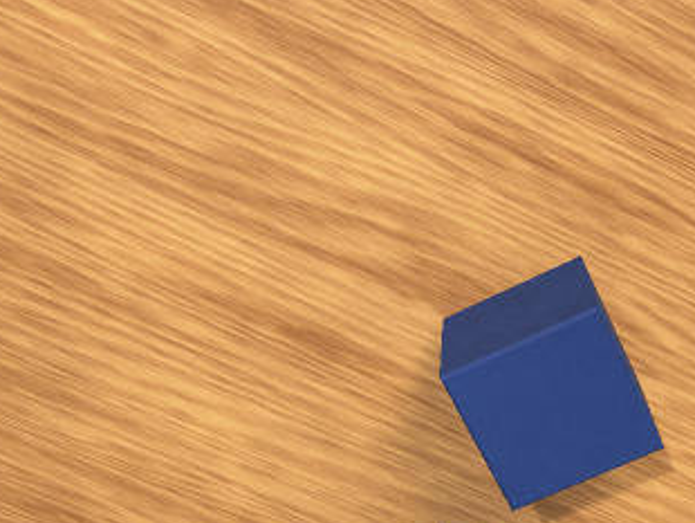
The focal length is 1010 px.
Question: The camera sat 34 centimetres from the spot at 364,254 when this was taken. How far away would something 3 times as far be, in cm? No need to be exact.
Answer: 102 centimetres

